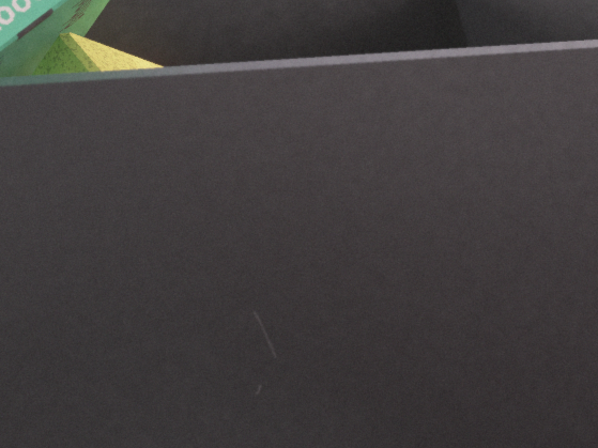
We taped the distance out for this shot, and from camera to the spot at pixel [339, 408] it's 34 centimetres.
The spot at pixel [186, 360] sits 32 centimetres from the camera.
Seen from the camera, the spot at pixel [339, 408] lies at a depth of 34 centimetres.
